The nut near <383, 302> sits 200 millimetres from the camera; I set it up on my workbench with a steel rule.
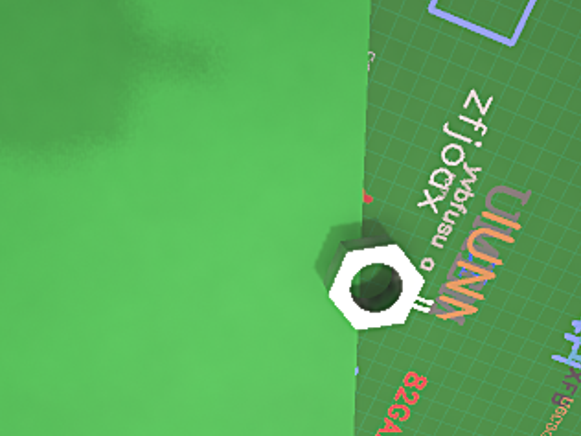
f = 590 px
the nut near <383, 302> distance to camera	200 millimetres.
